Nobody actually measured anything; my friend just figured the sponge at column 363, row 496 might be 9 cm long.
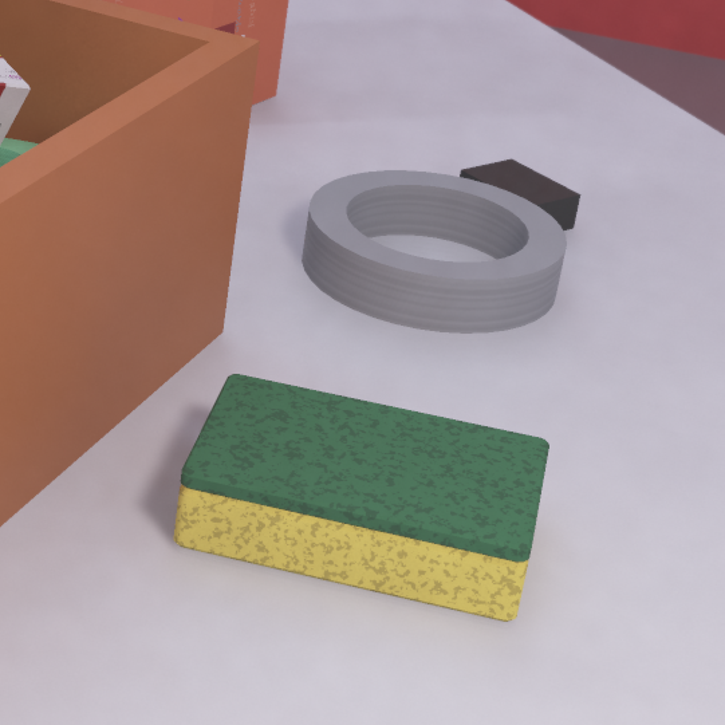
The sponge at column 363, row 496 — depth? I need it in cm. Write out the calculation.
True span ≈ 11.0 cm
Edge pixels: (188, 458), (534, 532)
Apparent span = √((534 − 188)² + (532 − 458)²) = 354 px
Focal length ≈ 2040 px
Distance = focal length × true span / apparent span = 2040 × 11.0 / 354 = 63.4 cm
